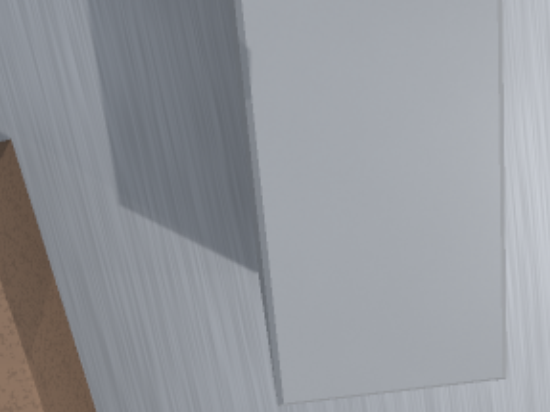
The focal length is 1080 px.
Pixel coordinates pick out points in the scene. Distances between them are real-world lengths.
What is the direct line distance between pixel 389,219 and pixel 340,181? 12 mm
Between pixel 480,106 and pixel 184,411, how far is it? 127 mm
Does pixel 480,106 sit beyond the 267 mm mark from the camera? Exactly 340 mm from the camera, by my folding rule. yes
